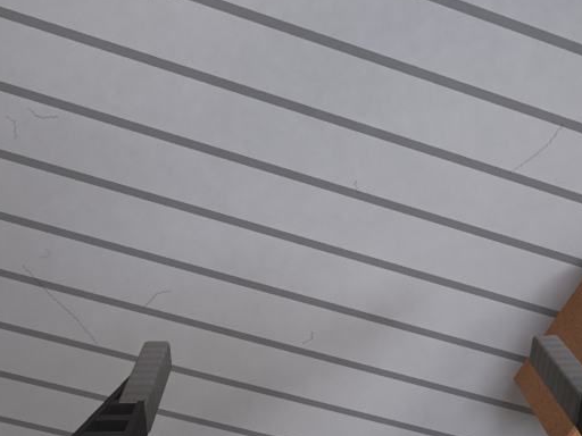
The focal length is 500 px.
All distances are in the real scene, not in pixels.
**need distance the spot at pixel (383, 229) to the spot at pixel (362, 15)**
7.4 centimeters

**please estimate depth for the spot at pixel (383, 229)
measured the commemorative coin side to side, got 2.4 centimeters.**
18.1 centimeters

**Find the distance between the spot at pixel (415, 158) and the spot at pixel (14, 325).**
16.1 centimeters

